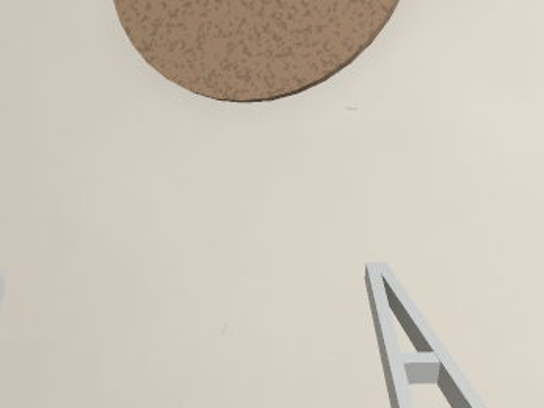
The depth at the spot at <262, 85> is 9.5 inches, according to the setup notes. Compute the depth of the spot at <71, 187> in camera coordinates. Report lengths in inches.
10.4
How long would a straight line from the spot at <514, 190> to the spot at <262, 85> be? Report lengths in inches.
3
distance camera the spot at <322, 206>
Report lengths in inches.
9.3
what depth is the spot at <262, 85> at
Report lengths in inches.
9.5
